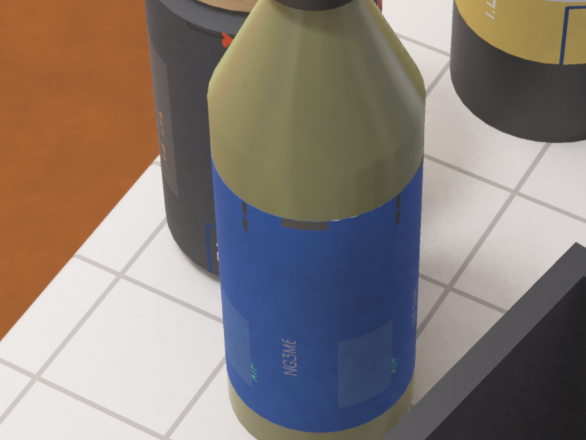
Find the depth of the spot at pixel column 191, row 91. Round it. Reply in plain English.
It's roughly 26 inches from the lens.
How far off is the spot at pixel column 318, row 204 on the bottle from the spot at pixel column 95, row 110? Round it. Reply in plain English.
Somewhere around 57 inches.
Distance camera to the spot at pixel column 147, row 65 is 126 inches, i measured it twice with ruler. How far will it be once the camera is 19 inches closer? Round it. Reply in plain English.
That comes to 107 inches.
